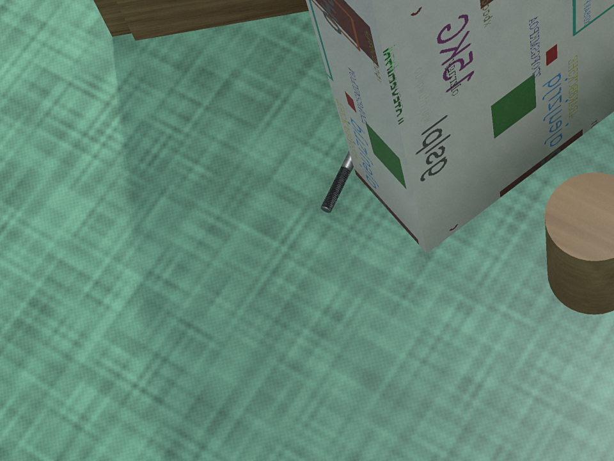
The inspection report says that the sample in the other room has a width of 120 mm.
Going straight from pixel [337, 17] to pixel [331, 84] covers 58 mm.
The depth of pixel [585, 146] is 505 mm.
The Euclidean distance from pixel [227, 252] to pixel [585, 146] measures 125 mm.
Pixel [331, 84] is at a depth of 458 mm.
